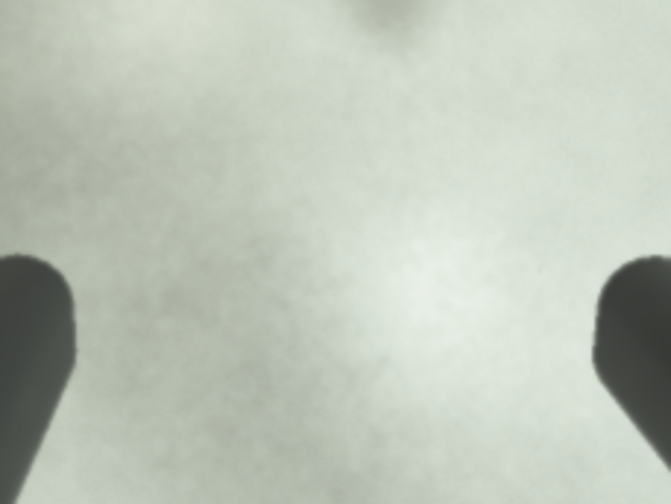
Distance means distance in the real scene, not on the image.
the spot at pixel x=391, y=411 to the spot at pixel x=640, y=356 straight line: 11.1 centimetres
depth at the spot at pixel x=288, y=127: 17.9 centimetres
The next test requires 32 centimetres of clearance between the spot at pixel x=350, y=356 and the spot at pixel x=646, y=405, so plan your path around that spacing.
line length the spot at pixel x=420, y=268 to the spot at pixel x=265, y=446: 5.7 centimetres
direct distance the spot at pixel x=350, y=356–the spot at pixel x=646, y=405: 10.5 centimetres
